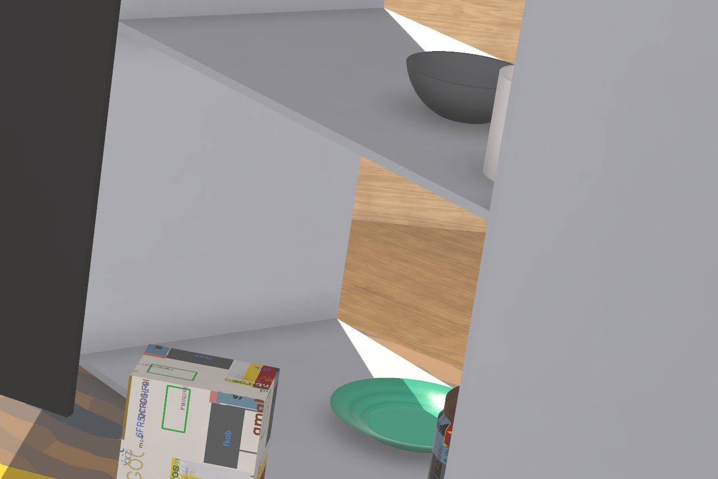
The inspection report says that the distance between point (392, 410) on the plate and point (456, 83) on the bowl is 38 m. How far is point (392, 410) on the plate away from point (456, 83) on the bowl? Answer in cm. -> It looks closer to 38 cm, so I'd double-check that 38 m.
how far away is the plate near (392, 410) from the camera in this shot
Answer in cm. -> Approximately 221 cm
